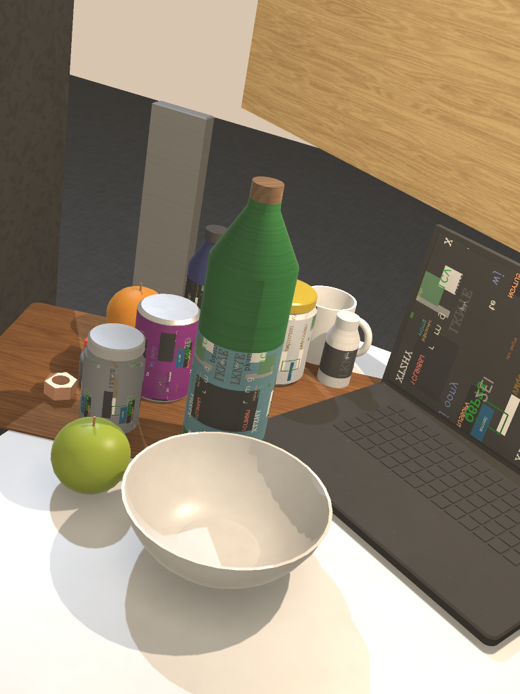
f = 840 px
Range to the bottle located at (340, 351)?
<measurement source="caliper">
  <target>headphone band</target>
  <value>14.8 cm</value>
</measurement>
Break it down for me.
Actual size ≈ 9.9 cm
Edge pixels: (331, 386), (349, 312)
Apparent size = √((349 - 331)² + (386 - 312)²) = 76 px
Depth = focal length × actual size / apparent size = 840 × 9.9 / 76 = 109.4 cm
